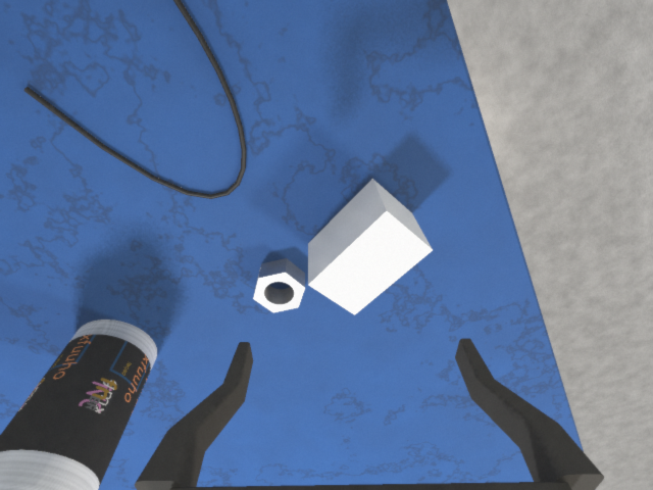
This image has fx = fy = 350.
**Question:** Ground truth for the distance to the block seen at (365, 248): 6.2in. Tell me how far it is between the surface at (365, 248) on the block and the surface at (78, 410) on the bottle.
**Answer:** 6.4in

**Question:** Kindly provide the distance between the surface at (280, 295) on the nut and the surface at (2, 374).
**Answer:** 8.1in

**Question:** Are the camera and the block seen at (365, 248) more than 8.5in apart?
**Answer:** No

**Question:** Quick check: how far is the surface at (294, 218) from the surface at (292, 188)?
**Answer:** 0.7in

